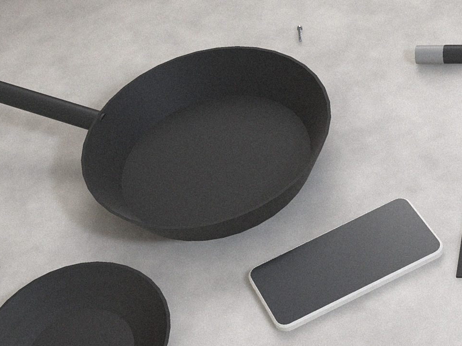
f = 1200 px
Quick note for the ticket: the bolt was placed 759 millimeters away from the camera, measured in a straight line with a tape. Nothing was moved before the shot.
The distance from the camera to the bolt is 759 millimeters.
